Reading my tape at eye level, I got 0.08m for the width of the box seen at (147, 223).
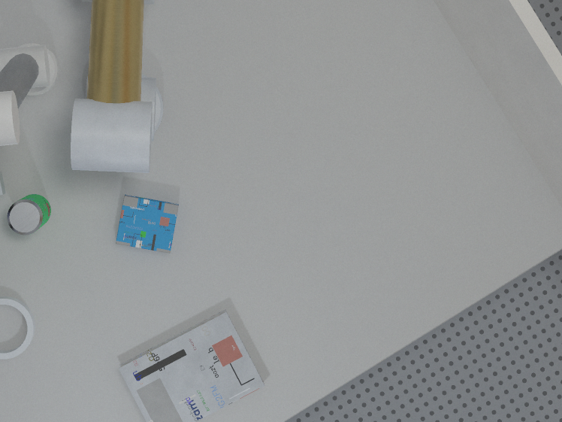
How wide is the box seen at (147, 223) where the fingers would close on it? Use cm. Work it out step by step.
Physical size: about 8.0 cm (given)
Answer: 8.0 cm
